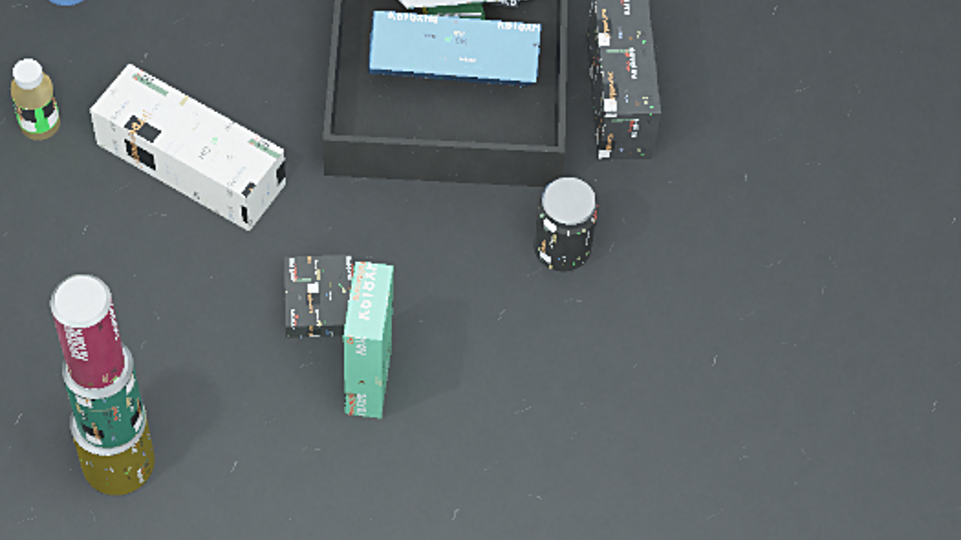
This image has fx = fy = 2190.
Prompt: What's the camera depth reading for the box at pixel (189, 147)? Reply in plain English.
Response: The camera sees the box at pixel (189, 147) at a depth of 2.35 m.

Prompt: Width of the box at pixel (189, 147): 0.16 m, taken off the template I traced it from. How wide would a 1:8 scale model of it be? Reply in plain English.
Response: Going by the figure you gave, it's 0.02 m.

